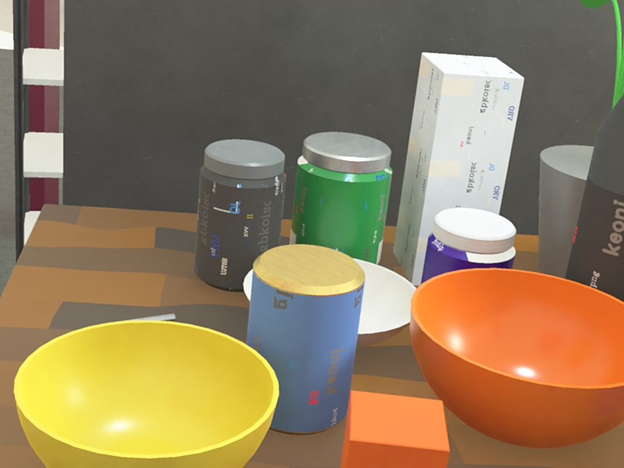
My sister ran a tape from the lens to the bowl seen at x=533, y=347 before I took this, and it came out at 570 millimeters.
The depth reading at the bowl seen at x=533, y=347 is 570 millimeters.
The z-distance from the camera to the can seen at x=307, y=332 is 470 millimeters.
